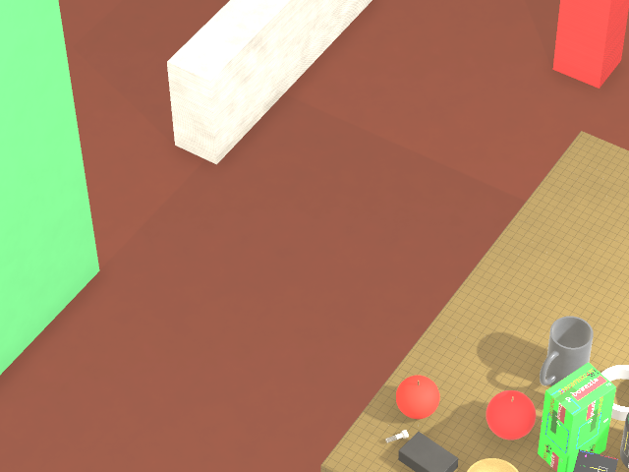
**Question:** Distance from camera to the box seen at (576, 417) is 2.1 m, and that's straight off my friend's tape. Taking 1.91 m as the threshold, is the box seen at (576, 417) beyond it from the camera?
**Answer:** yes

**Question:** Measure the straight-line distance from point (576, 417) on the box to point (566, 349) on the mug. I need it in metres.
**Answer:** 0.13 m

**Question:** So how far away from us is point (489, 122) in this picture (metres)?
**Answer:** 3.54 m

